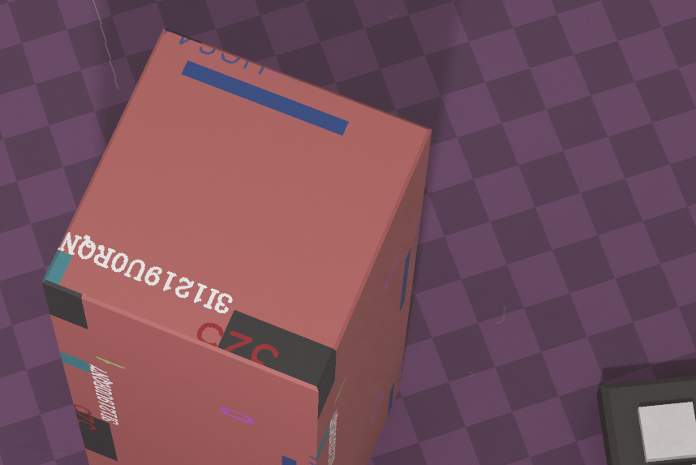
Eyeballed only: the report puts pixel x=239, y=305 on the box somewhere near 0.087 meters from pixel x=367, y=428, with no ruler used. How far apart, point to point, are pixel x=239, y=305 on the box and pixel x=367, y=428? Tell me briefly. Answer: Straight-line distance, pixel x=239, y=305 on the box to pixel x=367, y=428: 0.155 meters.
